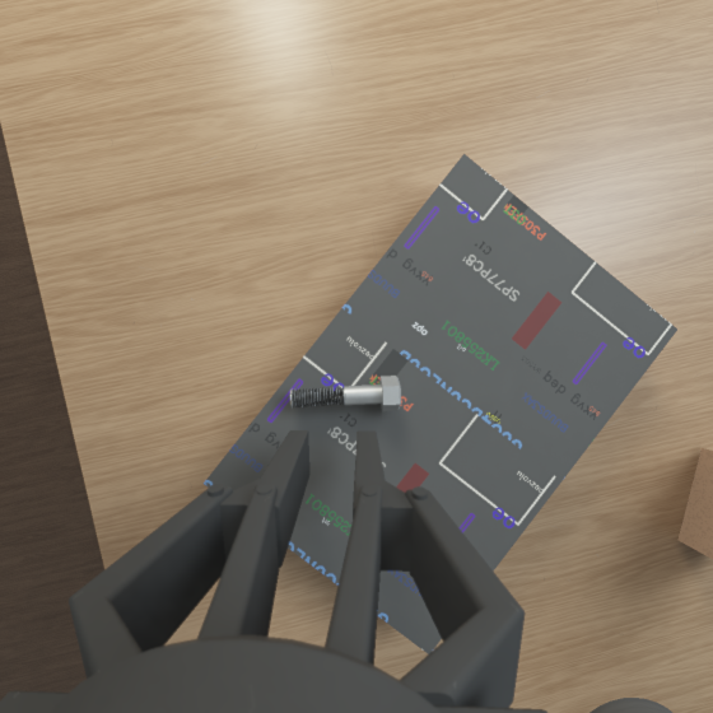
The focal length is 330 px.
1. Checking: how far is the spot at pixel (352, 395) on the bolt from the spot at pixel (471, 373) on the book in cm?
6.7 centimeters
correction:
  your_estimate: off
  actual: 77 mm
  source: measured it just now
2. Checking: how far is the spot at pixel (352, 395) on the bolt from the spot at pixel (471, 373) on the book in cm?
7.7 centimeters
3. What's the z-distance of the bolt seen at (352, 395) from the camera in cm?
19 centimeters
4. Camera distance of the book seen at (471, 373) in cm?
20.7 centimeters
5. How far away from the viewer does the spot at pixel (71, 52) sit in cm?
23.3 centimeters
